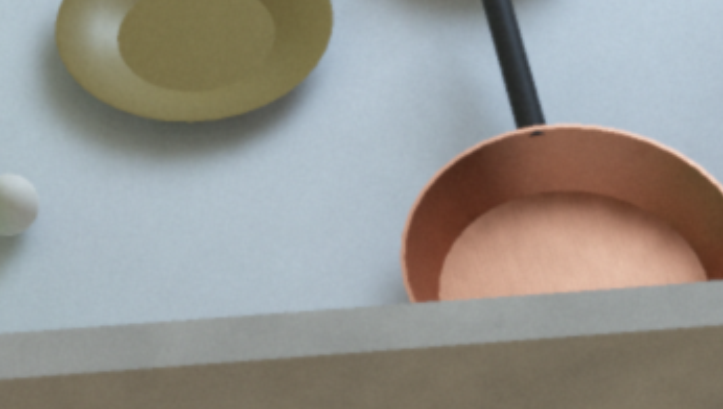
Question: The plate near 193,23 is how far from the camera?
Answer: ~1.53 metres

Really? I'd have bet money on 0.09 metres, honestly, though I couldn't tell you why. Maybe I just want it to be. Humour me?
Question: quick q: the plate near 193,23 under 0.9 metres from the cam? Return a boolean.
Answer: False

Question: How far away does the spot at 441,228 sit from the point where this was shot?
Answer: ~1.37 metres

